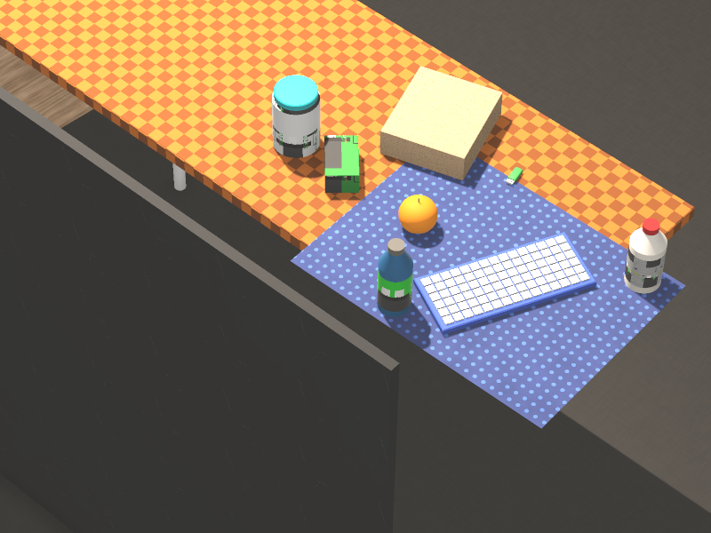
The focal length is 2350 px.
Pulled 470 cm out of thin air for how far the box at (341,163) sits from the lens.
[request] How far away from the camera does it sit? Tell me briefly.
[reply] Close to 433 cm.
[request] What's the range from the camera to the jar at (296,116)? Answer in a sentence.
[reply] That's 431 cm.
